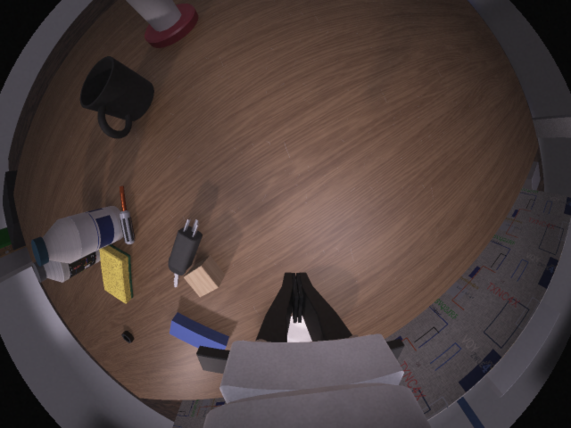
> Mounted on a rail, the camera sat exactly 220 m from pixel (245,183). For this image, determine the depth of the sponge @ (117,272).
Around 207 millimeters
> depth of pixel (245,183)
About 215 millimeters, going by the photo. Is 220 m a typo?
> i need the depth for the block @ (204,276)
Around 200 millimeters
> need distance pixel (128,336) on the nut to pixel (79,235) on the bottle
Around 277 millimeters
